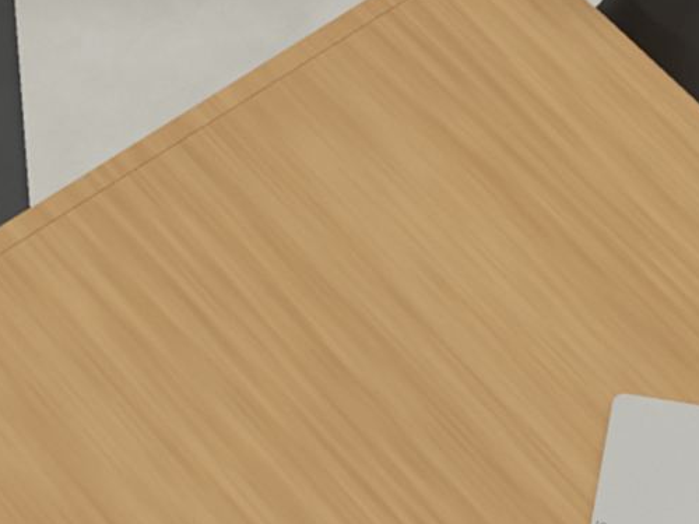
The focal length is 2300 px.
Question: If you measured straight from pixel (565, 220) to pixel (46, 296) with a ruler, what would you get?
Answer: Just about 14.7 cm.

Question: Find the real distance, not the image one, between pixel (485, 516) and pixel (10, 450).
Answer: Roughly 12.8 cm.

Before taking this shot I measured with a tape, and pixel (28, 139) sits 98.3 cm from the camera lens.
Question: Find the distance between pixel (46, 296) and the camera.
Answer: That's 64.6 cm.

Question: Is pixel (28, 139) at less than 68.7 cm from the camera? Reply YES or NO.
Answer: NO.

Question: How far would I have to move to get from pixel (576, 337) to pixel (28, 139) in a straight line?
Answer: It comes to 41 cm.

